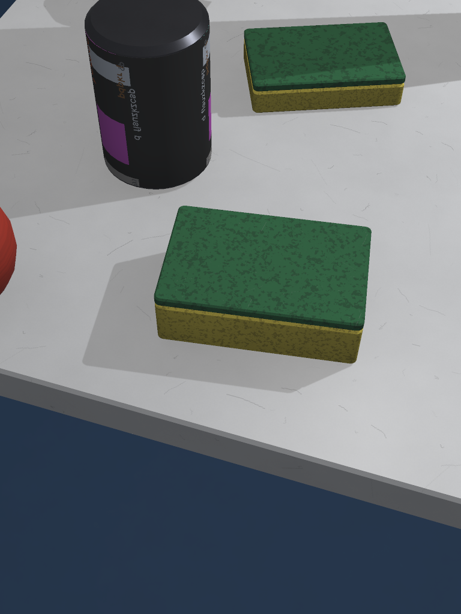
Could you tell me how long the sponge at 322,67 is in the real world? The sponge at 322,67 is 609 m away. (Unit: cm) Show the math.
609 m can't be right, so I'll go by the picture.
Distance ≈ 60.9 cm
Opposite edges: (246, 71), (400, 62)
Apparent size = √((400 − 246)² + (71 − 62)²) = 154 px
Focal length ≈ 840 px
Actual size = distance × apparent size / focal length = 60.9 × 154 / 840 = 11.2 cm
